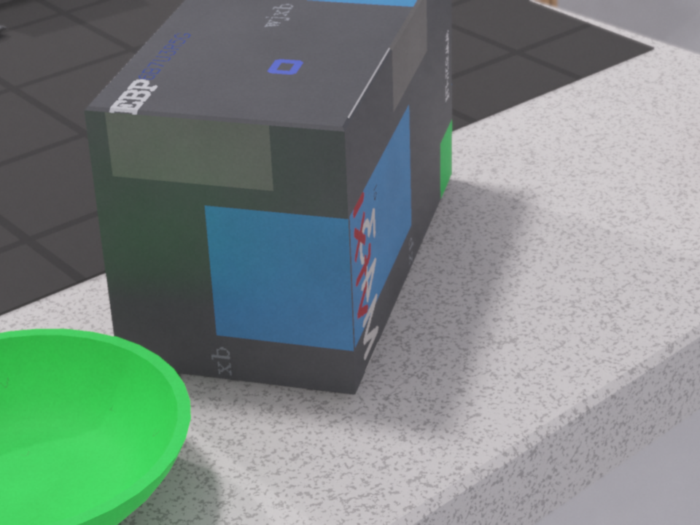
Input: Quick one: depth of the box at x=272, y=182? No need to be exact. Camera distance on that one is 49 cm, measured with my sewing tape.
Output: 49 cm.
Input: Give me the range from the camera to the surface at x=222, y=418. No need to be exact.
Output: ~52 cm.
